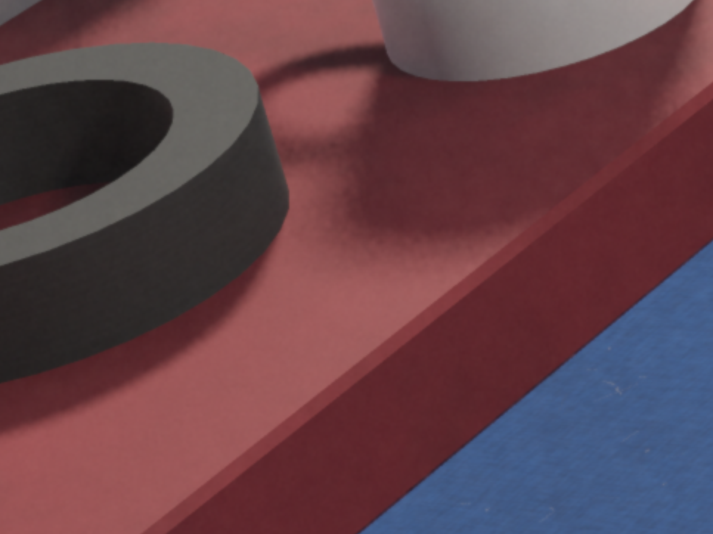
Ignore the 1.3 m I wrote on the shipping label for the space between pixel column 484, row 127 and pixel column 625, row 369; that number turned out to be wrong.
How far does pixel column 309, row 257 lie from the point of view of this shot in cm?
93.6 centimeters
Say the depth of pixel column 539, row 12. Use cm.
98.7 centimeters
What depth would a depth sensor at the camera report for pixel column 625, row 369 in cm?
262.5 centimeters
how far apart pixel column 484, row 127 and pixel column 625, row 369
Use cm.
165.9 centimeters
